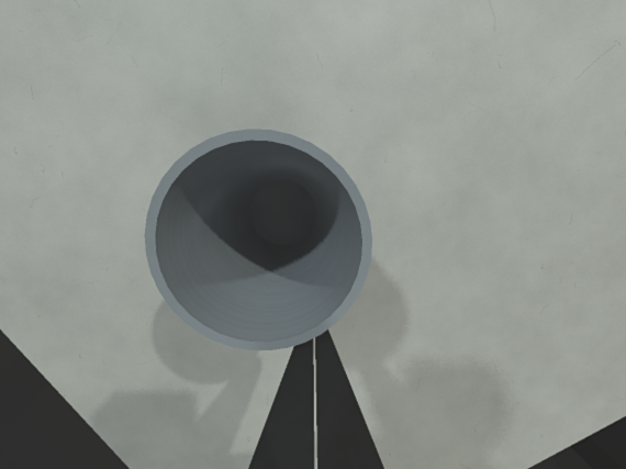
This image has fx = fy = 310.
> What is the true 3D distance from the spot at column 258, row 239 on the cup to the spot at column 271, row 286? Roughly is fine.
0.06 meters.
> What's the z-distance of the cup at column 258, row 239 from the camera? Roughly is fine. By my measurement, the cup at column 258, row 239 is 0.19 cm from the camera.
That 0.19 cm doesn't fit this picture. I'd estimate 0.19 meters.
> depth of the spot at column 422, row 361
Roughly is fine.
0.22 meters.
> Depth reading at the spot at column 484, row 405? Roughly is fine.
0.23 meters.
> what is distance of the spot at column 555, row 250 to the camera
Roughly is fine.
0.21 meters.
